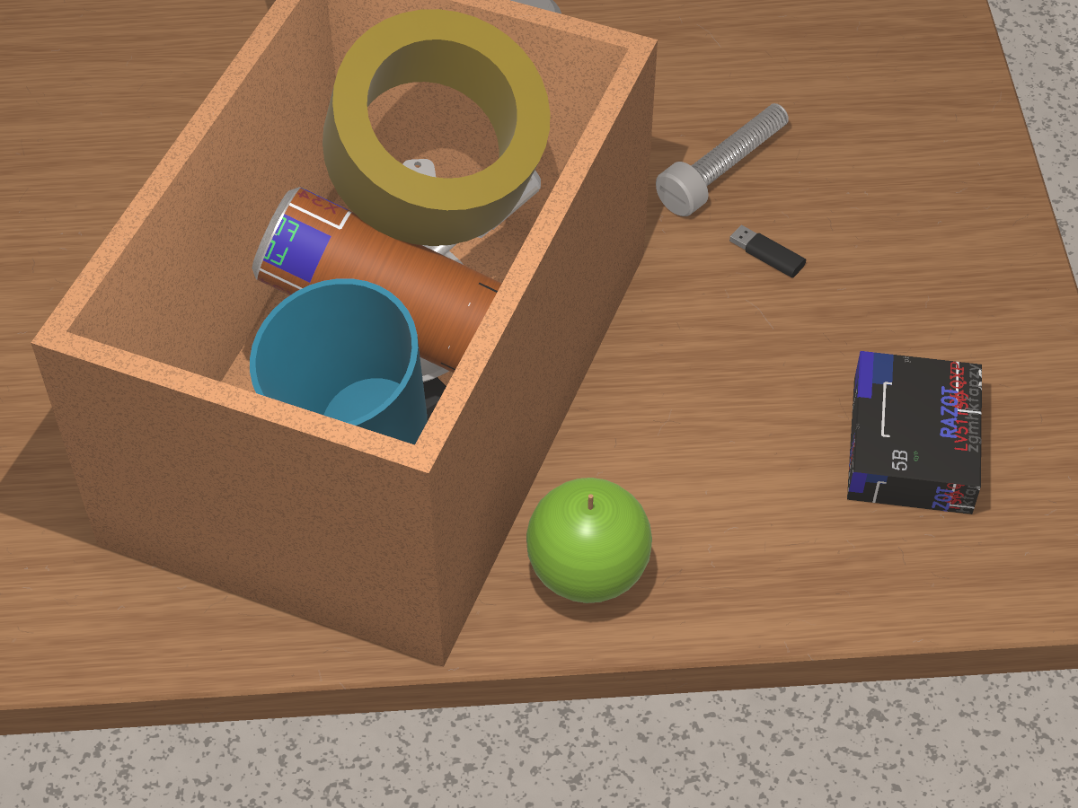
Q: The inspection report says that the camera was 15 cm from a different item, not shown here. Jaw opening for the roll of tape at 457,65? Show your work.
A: Distance from the camera ~ 96.9 cm
Edge pixels: (336, 78), (531, 176)
Size in the image = sqrt((531 - 336)**2 + (176 - 78)**2) = 218 px
Focal length ~ 1950 px
Physical size = distance from the camera * size in the image / focal length = 96.9 * 218 / 1950 = 10.8 cm
